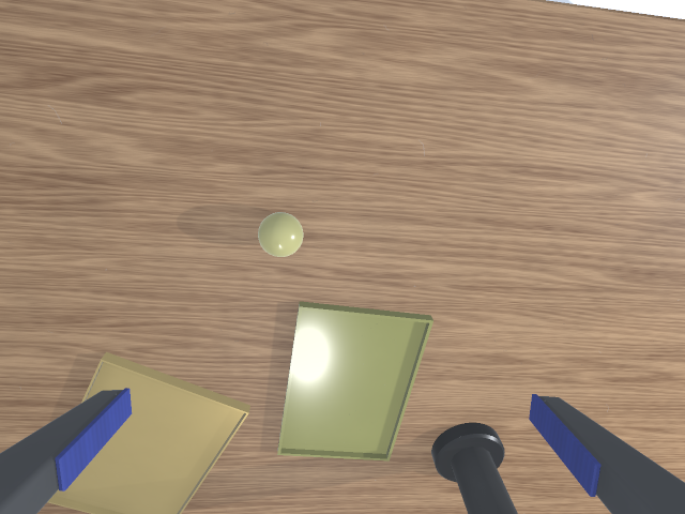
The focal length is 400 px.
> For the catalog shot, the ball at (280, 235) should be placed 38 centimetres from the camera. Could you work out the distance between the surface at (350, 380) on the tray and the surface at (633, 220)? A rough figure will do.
About 34 centimetres, straight-line.
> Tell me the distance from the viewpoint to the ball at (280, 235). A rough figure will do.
The ball at (280, 235) sits about 34 centimetres away.
